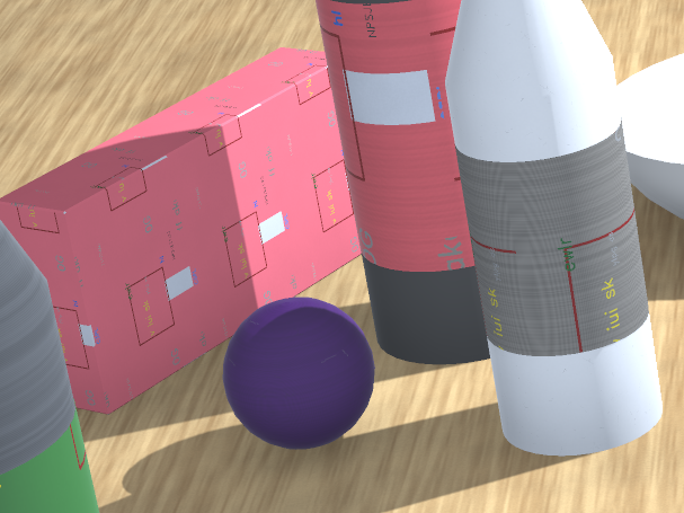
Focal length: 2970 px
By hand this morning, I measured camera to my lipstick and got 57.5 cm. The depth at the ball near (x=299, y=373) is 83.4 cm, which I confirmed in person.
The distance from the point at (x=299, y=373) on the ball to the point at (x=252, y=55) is 39.1 cm.
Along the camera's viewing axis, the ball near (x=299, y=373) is 83.4 cm out.
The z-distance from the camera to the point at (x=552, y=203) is 79.7 cm.
